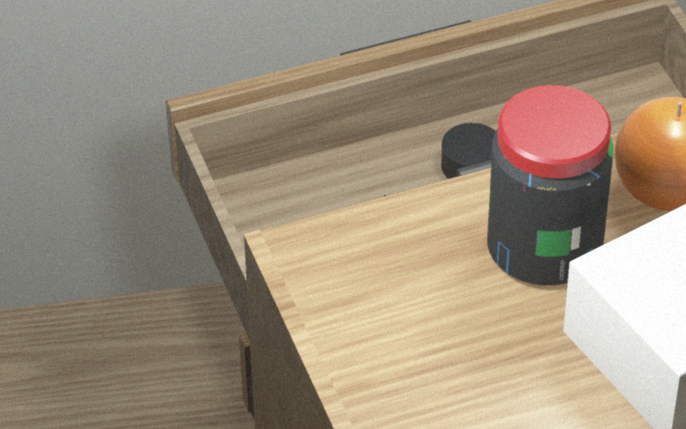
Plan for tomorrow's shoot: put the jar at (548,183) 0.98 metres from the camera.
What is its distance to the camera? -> 1.28 metres
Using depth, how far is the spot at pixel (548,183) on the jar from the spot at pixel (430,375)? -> 0.13 metres
